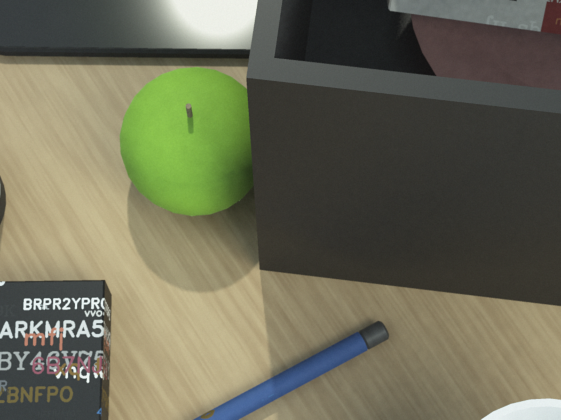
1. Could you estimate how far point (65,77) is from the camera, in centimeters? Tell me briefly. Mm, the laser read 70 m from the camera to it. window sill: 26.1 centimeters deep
It looks closer to 70.4 centimeters, so I'd double-check that 70 m.
